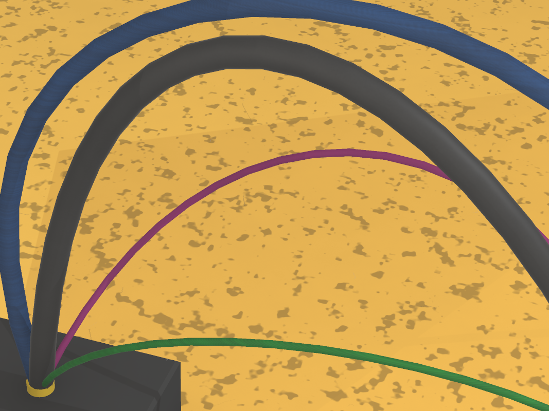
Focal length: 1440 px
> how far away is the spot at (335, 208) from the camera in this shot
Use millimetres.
982 millimeters
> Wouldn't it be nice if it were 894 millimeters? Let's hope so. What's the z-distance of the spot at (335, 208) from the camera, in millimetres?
982 millimeters
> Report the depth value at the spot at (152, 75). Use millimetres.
582 millimeters
